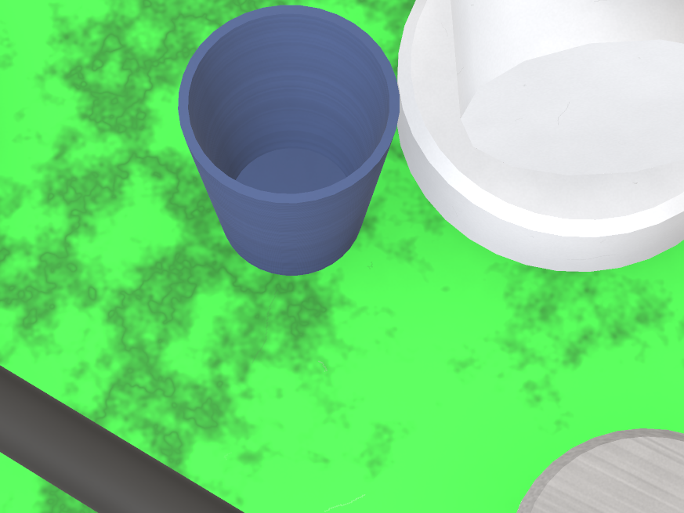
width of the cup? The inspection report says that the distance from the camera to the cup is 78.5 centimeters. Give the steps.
Distance from the camera: about 78.5 cm (from the question)
Endpoints: (178, 98), (380, 171)
Size in the image = sqrt((380 - 178)^2 + (171 - 98)^2) = 215 px
Focal length: about 2790 px
Physical size = distance from the camera * size in the image / focal length = 78.5 * 215 / 2790 = 6.0 cm
